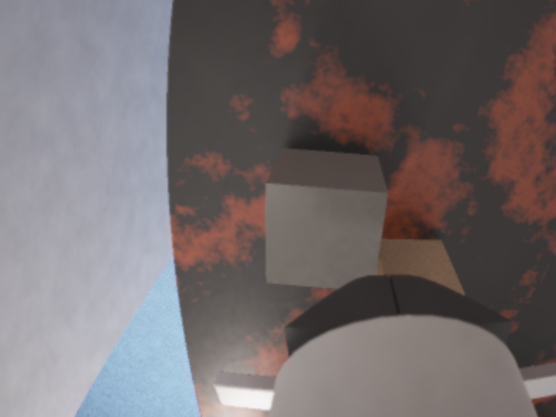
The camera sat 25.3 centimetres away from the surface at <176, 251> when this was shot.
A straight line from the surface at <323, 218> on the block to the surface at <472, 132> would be 10 centimetres long.
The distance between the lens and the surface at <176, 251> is 25.3 centimetres.
